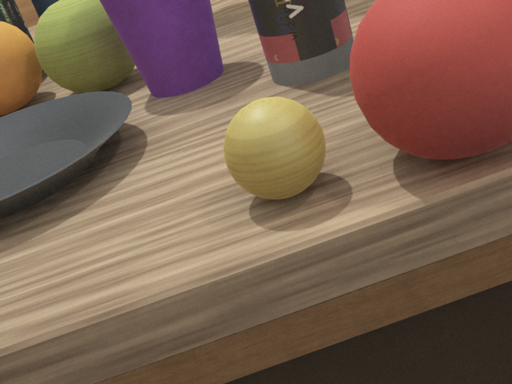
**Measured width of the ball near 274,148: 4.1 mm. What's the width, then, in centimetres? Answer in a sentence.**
I think there's been a mix-up: it looks like 4.1 centimetres, not 4.1 mm.

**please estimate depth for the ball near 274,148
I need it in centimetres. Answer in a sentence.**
I'd estimate 25.6 centimetres.

